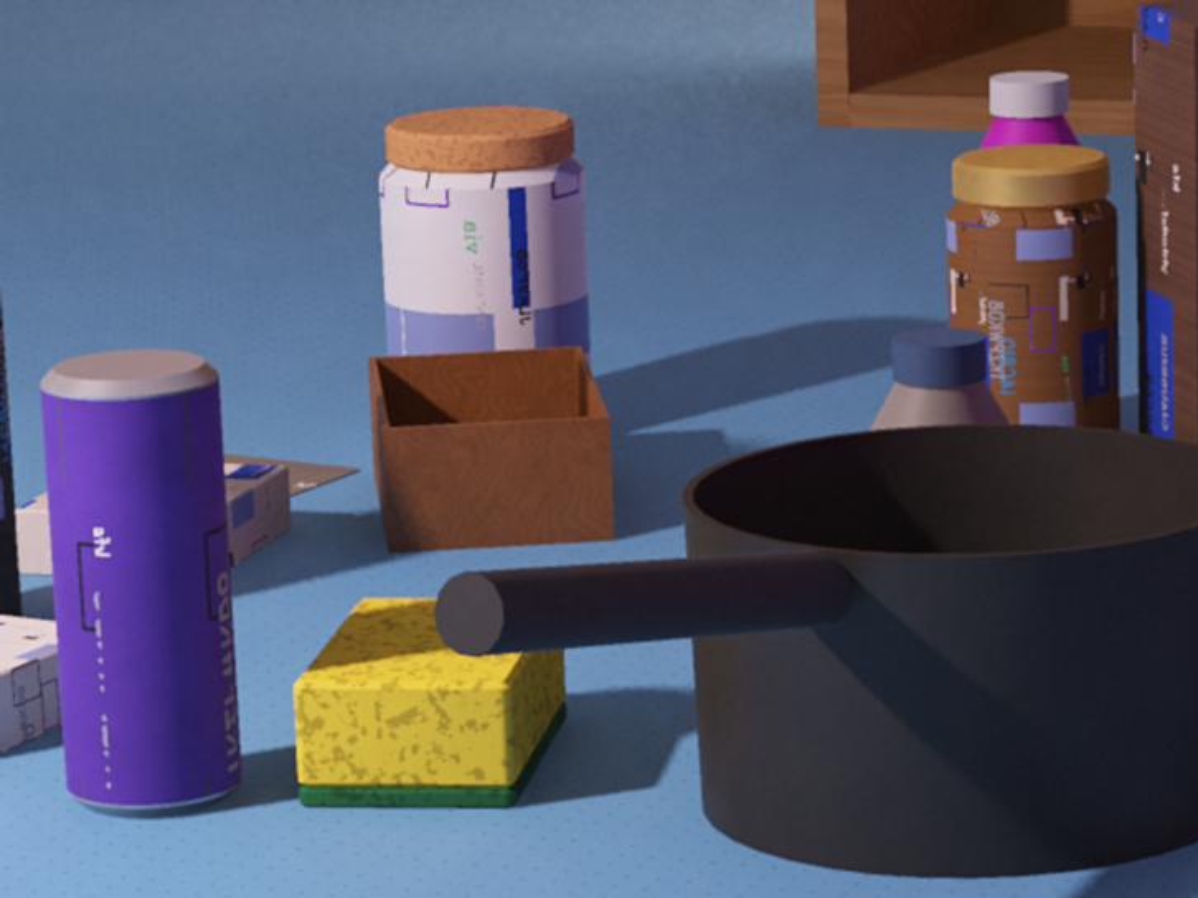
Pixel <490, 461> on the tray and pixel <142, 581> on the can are 0.34 meters apart.
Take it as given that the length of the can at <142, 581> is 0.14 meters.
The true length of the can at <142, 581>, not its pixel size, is 0.14 meters.
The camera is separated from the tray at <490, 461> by 1.88 meters.
